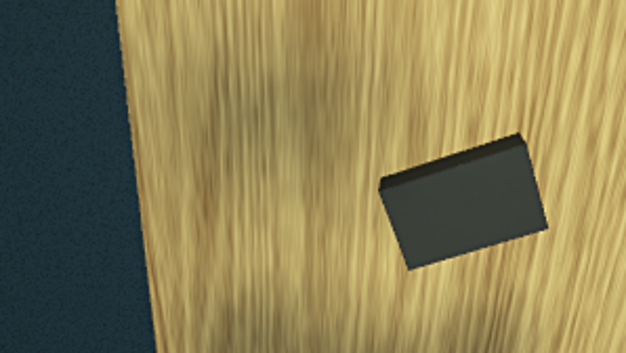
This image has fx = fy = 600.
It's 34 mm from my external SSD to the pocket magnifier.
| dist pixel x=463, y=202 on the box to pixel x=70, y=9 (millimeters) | 1053 |
